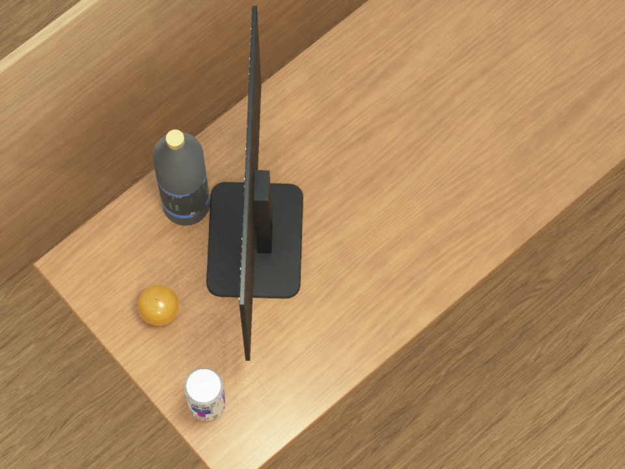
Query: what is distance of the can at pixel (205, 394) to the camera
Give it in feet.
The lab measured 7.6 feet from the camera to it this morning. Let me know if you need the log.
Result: 7.6 feet
